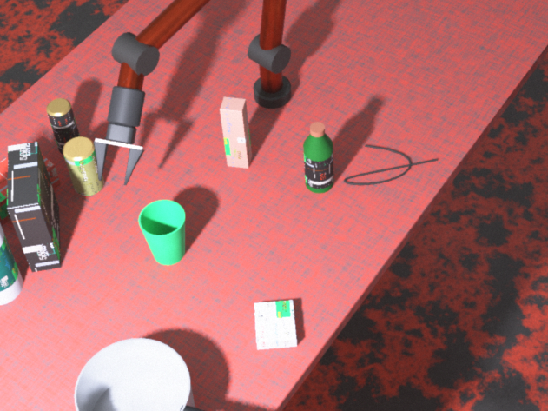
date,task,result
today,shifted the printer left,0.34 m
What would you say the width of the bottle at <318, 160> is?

0.06 m

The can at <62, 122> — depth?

2.28 m

